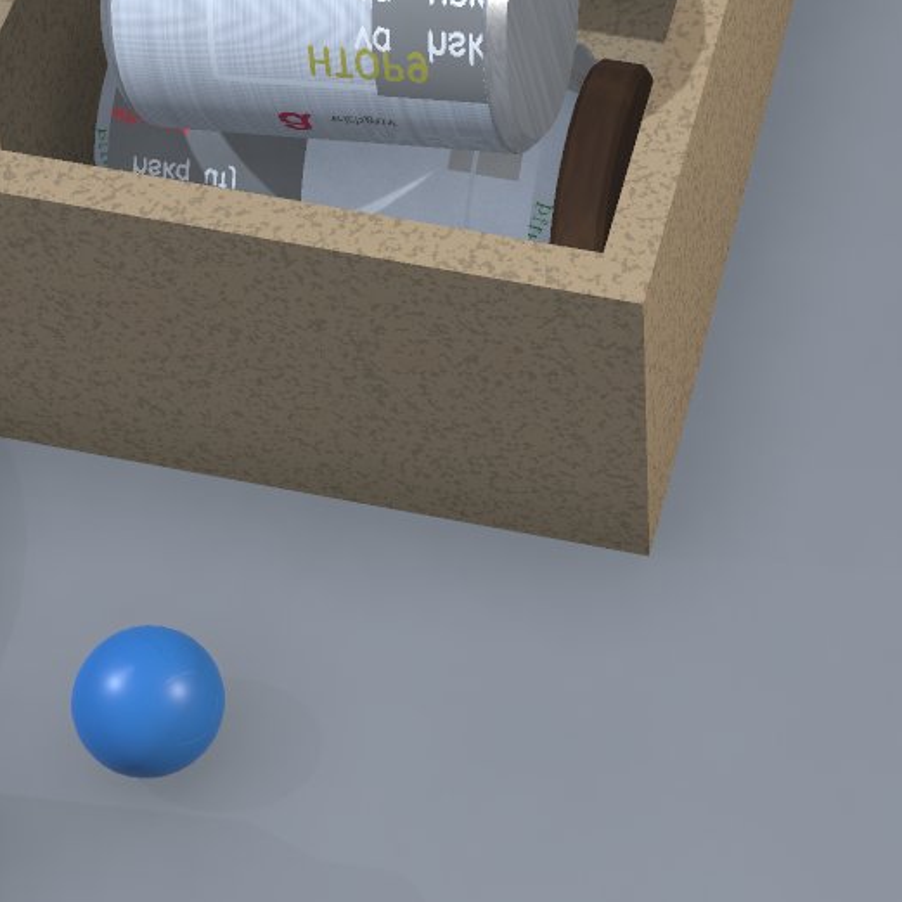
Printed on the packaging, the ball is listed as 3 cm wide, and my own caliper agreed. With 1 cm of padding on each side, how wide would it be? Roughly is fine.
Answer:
5 cm.
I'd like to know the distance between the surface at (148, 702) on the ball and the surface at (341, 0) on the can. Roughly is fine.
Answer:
14 cm.
